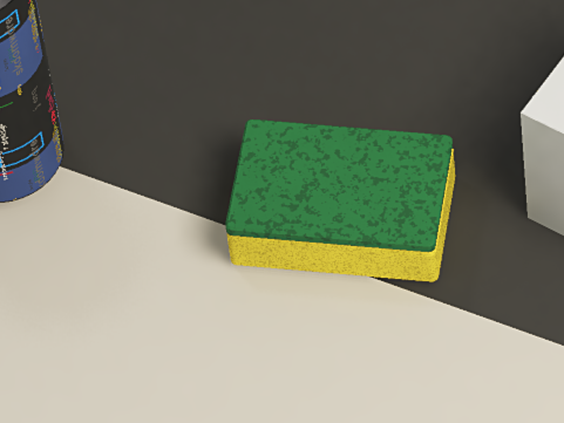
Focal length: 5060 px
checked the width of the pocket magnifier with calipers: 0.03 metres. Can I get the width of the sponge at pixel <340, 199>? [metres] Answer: 0.06 metres.
